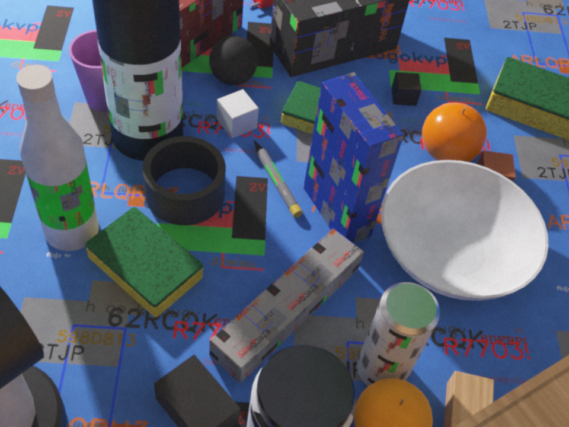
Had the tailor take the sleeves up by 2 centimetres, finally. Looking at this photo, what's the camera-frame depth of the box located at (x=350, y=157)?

About 75.7 centimetres.

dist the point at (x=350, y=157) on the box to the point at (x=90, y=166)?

About 32.7 centimetres.

